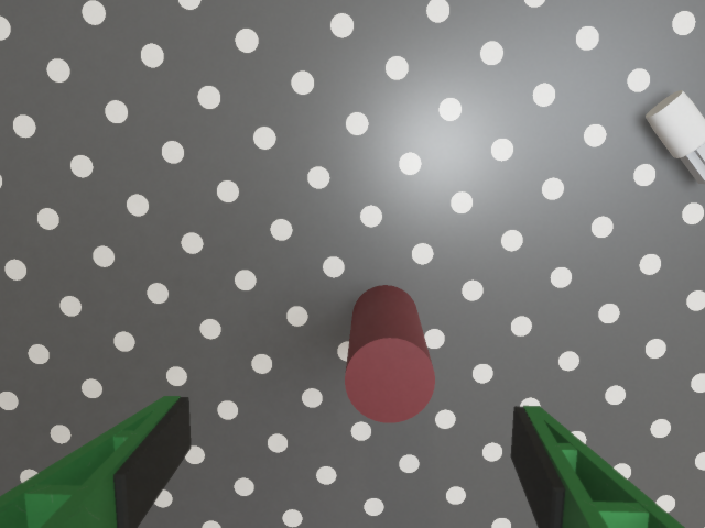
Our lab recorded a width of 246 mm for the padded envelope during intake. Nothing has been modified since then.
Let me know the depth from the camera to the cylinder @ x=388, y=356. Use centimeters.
17.9 cm

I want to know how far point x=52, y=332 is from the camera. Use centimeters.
25.6 cm

